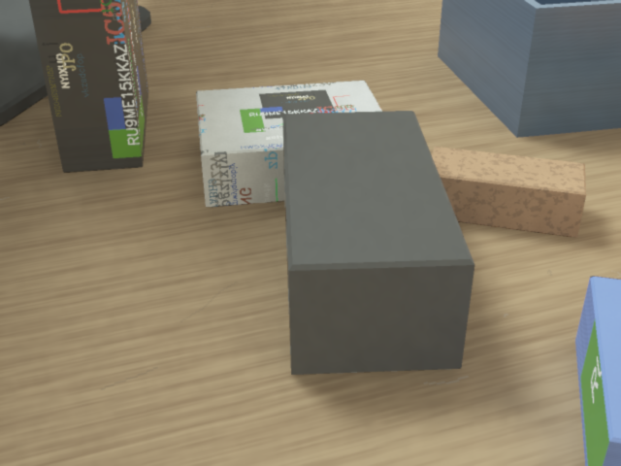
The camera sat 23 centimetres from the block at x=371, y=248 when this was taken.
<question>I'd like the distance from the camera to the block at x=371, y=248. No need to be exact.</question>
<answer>23 centimetres</answer>
